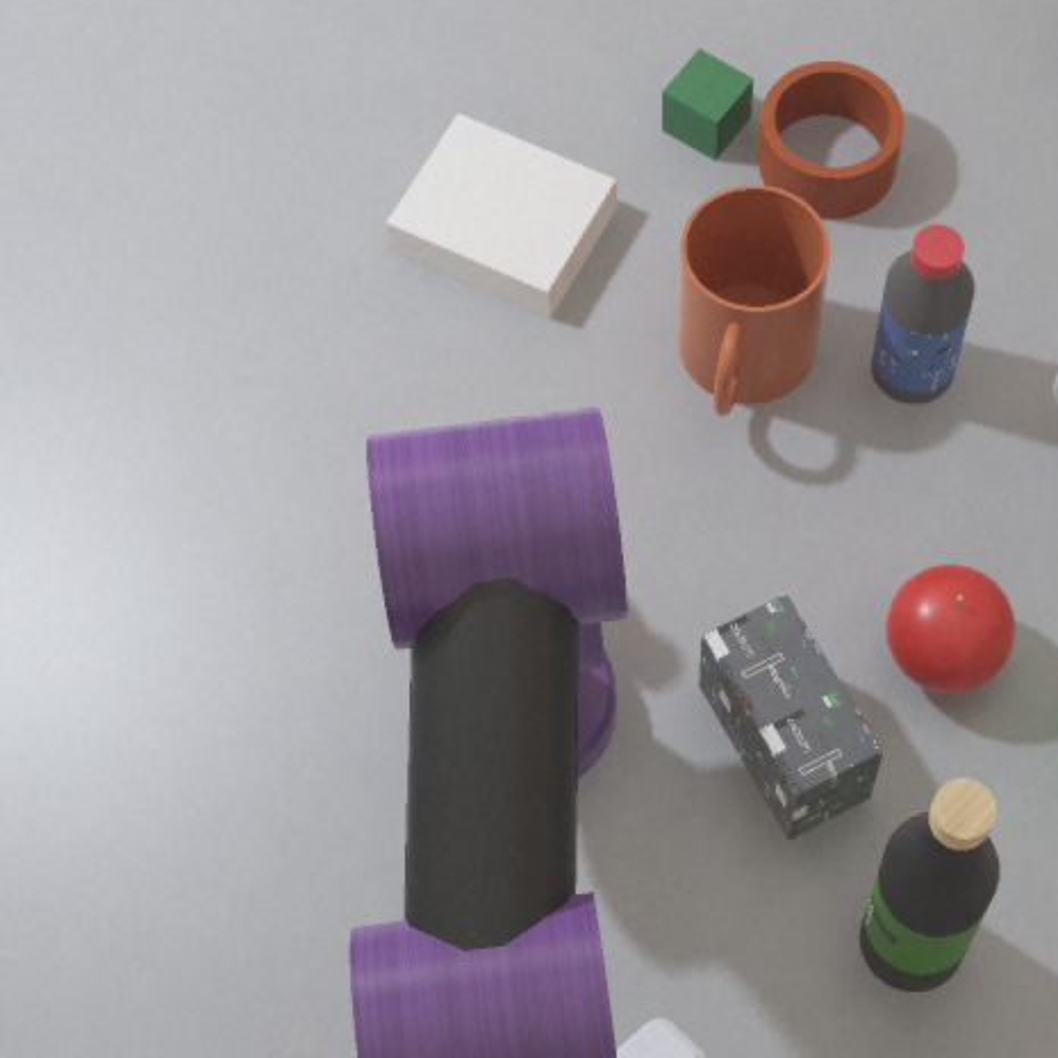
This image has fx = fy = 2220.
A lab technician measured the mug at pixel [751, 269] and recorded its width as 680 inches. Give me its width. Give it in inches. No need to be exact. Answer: Roughly 3 inches. The 680 inches figure must have the wrong number or unit.
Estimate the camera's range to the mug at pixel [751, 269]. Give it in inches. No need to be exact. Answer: 56 inches.
